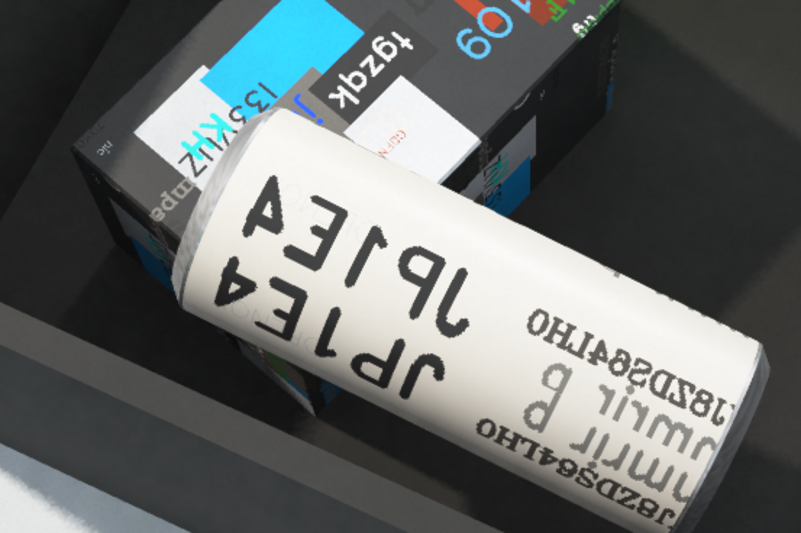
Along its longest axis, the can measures 13 centimeters.
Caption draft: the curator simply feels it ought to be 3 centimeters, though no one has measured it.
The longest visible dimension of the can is 13 centimeters.
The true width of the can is 5 centimeters.
